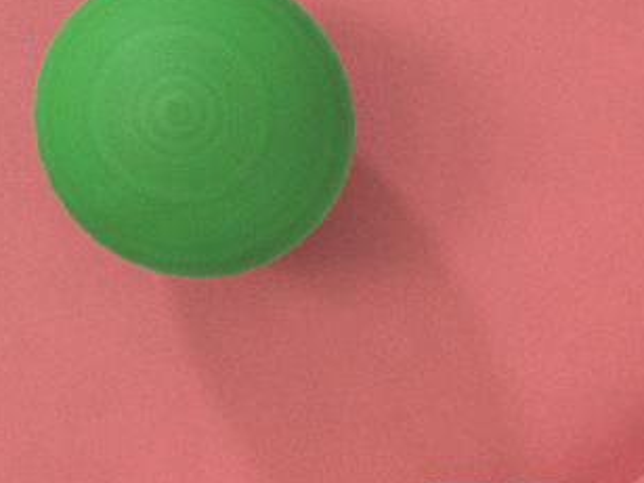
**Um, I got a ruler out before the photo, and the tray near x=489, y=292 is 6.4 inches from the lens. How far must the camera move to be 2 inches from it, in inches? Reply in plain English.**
Going by the figure you gave, it's 4.4 inches.

